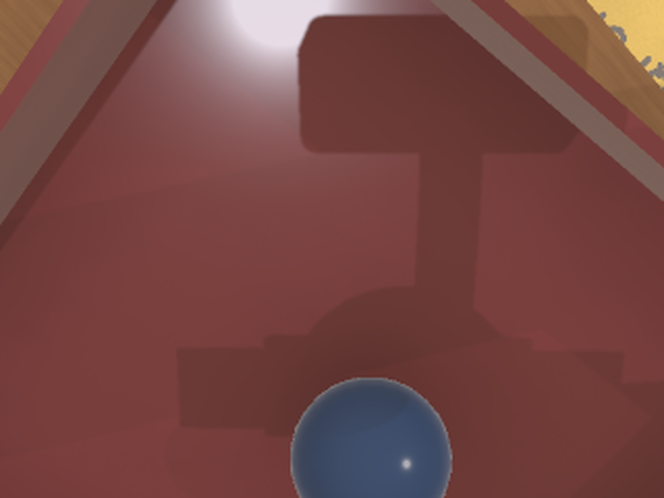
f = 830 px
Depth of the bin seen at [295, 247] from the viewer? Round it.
23cm
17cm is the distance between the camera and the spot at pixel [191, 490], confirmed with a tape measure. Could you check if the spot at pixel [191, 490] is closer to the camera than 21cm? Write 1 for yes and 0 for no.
1
